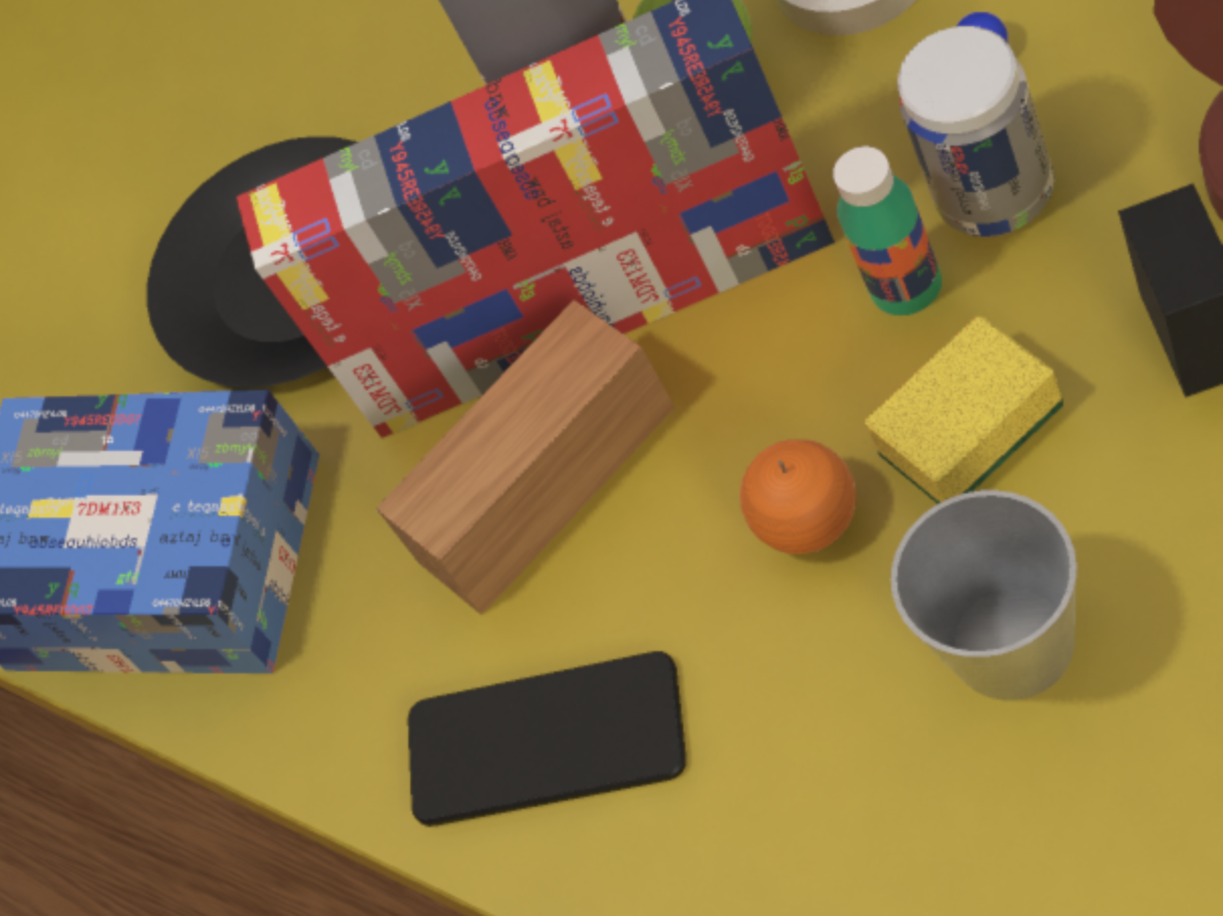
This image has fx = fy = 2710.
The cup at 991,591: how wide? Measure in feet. 0.3 feet
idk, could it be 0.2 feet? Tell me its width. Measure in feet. 0.3 feet
